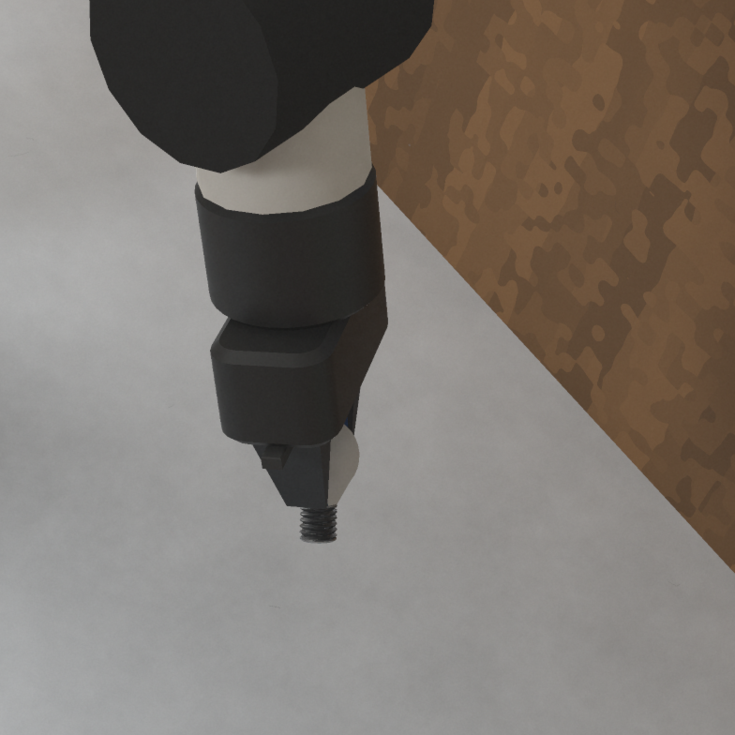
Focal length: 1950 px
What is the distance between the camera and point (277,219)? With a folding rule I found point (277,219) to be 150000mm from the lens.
I think there's been a mix-up: it looks like 758mm, not 150000mm.

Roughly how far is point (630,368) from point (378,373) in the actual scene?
156mm.

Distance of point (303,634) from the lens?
1070mm.

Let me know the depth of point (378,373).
1212mm.

